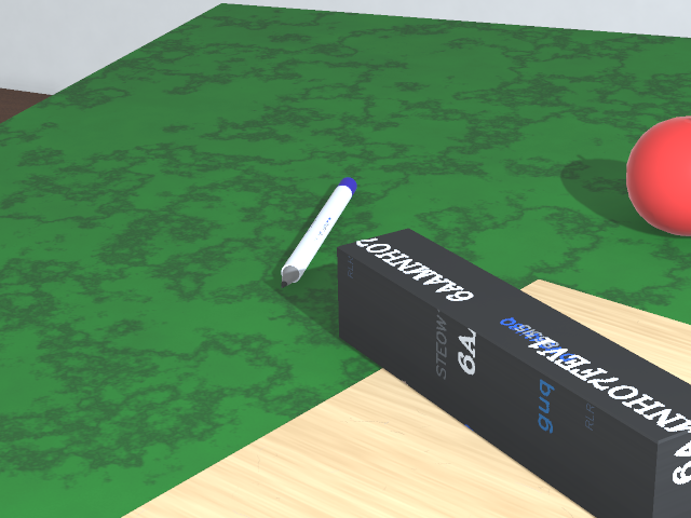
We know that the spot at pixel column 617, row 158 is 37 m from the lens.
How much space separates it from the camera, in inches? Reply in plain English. 37 m can't be right. It looks like about 36.8 in.
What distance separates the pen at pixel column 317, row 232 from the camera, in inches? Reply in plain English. It's 31.8 in away.
